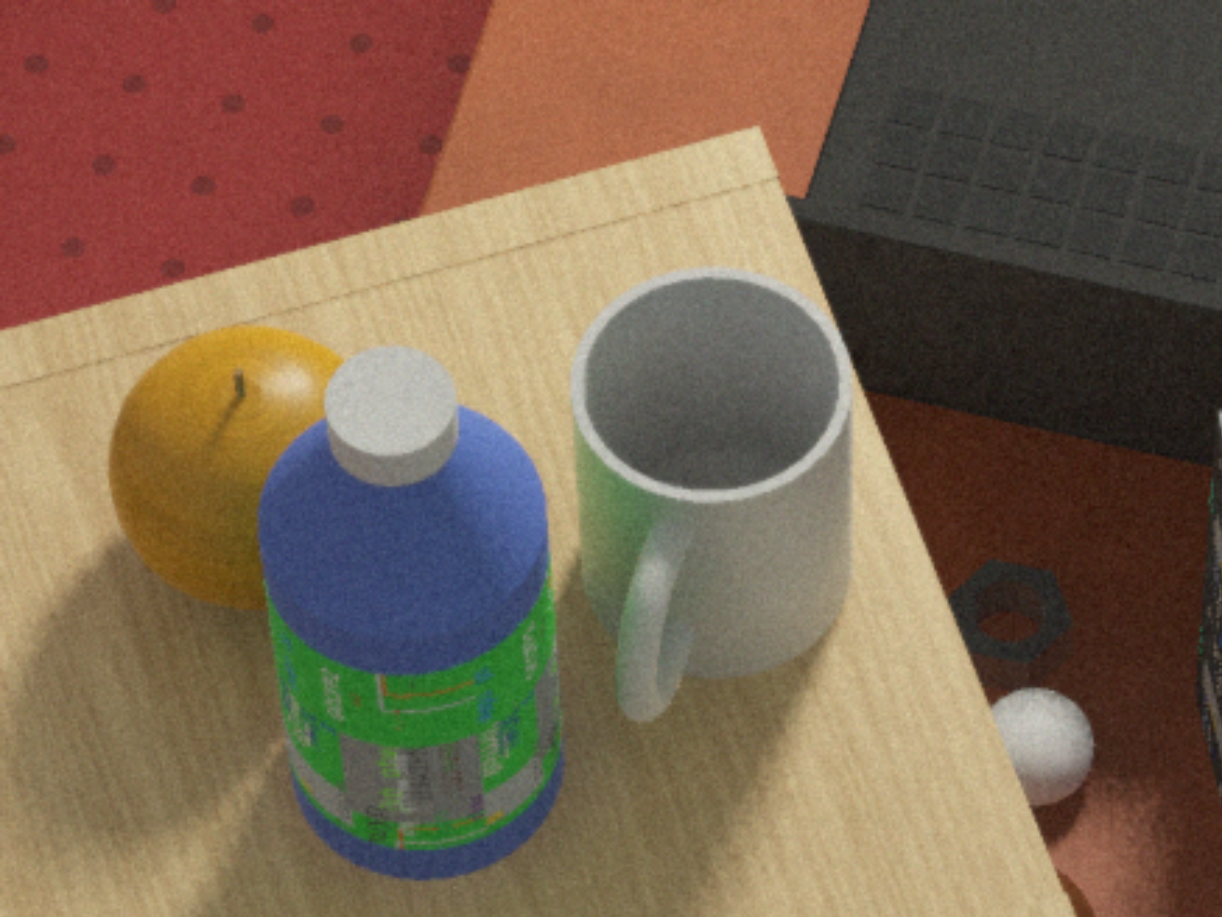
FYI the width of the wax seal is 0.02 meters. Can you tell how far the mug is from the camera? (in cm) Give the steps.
True span ≈ 6.7 cm
Edge pixels: (577, 494), (851, 494)
Span in the image = 851 - 577 = 274 px
Focal length ≈ 7090 px
Distance from the camera = focal length * true span / span in the image = 7090 * 6.7 / 274 = 173.4 cm
